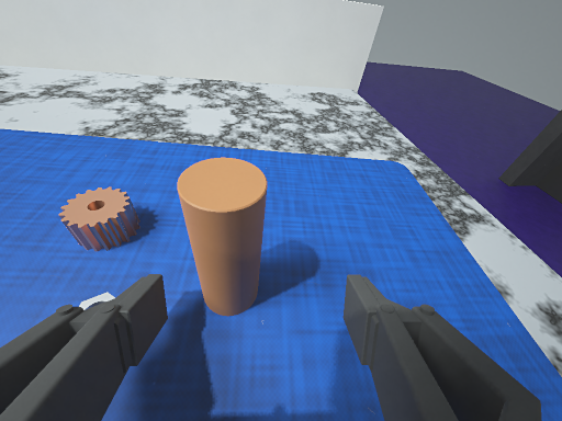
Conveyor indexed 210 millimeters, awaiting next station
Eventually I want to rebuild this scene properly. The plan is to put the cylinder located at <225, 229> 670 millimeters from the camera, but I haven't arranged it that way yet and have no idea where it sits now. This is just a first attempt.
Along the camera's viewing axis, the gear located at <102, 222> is 141 millimeters out.
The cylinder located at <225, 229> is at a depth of 82 millimeters.
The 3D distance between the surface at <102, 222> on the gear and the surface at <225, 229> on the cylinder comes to 104 millimeters.
